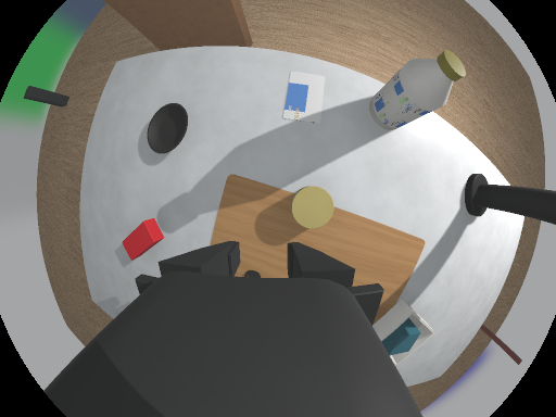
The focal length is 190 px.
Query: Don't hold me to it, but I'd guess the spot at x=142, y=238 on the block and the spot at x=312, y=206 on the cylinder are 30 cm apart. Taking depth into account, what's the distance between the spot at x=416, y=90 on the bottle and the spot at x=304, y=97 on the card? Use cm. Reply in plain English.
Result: A string stretched from the spot at x=416, y=90 on the bottle to the spot at x=304, y=97 on the card would measure 15.9 cm.
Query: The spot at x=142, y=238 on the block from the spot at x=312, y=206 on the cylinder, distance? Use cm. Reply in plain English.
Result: Measured in 3D, the distance from the spot at x=142, y=238 on the block to the spot at x=312, y=206 on the cylinder is 27.8 cm.
